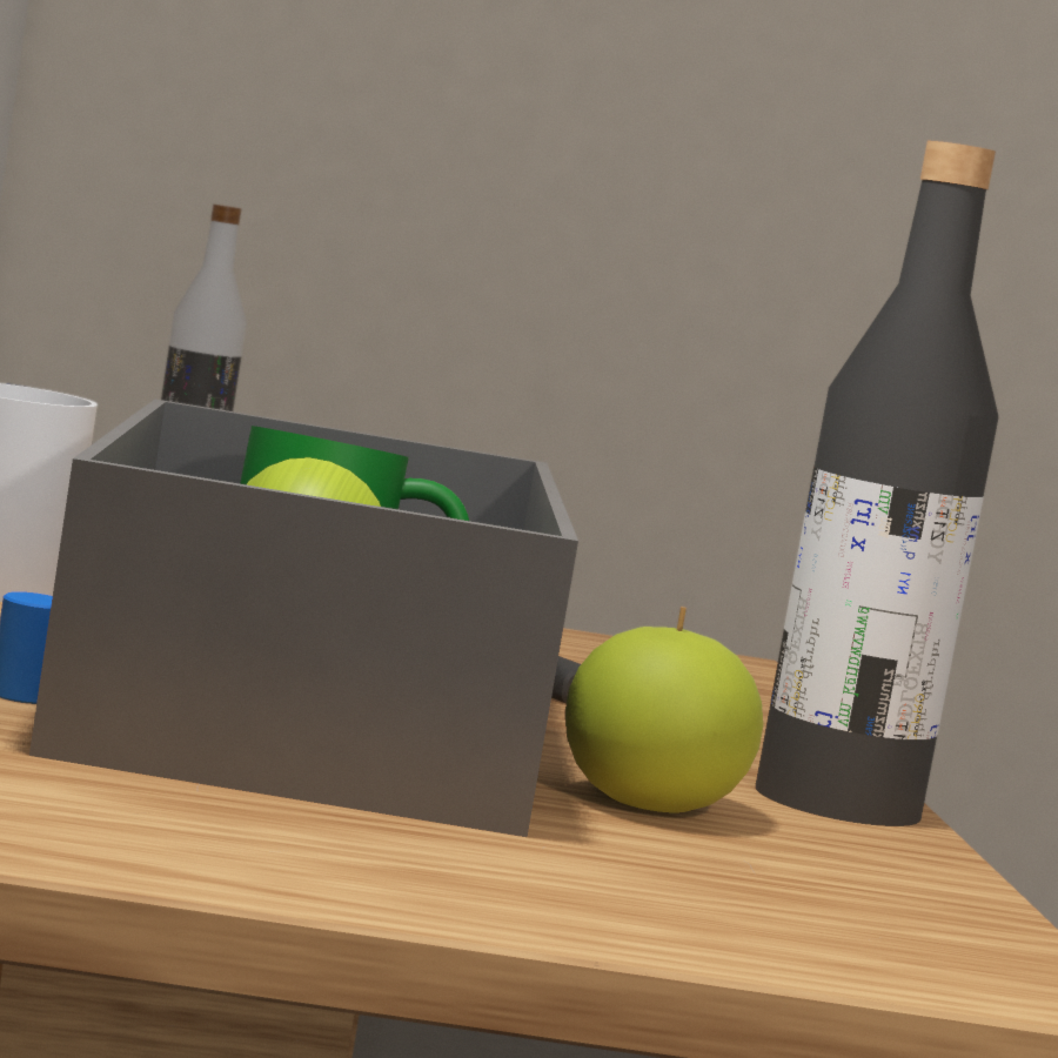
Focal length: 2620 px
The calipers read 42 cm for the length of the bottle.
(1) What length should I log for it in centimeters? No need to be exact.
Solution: 42
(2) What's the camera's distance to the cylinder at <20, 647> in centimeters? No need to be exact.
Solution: 157
